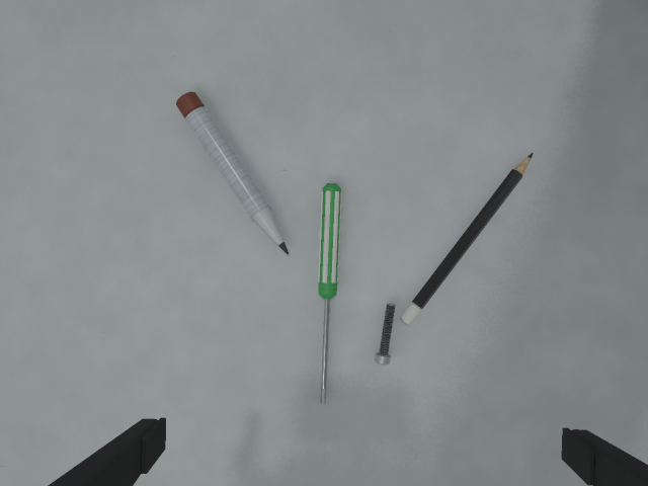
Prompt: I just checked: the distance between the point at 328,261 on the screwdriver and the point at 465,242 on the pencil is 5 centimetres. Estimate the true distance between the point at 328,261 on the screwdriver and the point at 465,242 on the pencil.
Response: 5 centimetres.

